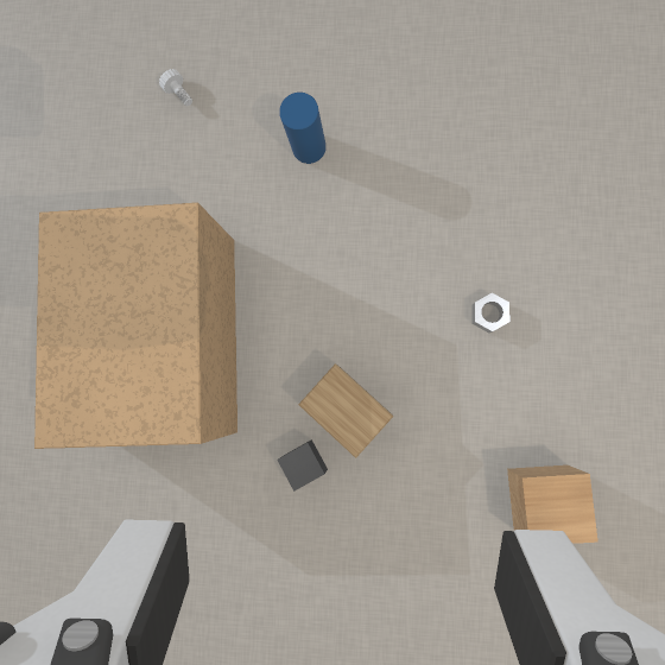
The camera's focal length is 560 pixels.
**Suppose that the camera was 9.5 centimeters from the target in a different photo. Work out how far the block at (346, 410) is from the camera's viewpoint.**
Estimated at 40.1 centimeters.

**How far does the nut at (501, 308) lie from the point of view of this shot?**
It's 42.4 centimeters away.

